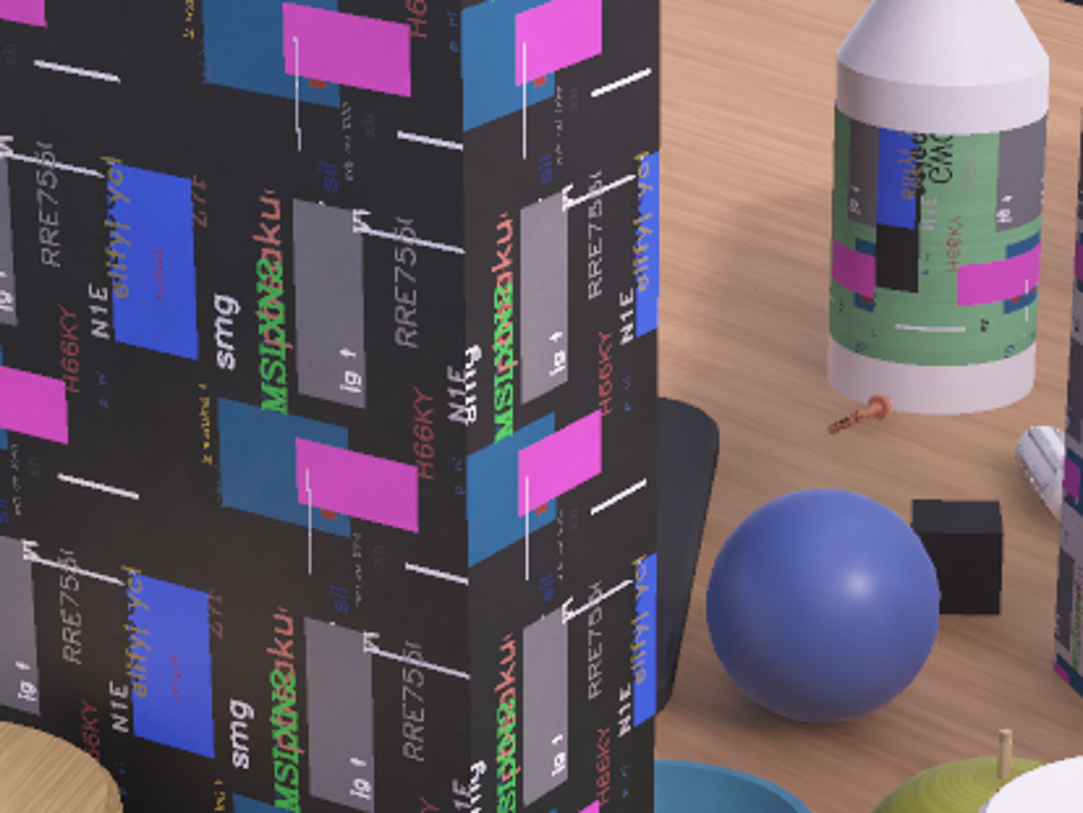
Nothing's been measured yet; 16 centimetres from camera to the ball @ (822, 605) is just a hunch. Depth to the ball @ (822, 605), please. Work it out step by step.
Physical size ≈ 5.5 cm
Edges: (707, 606), (937, 606)
Apparent size = 937 - 707 = 230 px
Focal length ≈ 3920 px
Distance = focal length × physical size / apparent size = 3920 × 5.5 / 230 = 93.7 cm
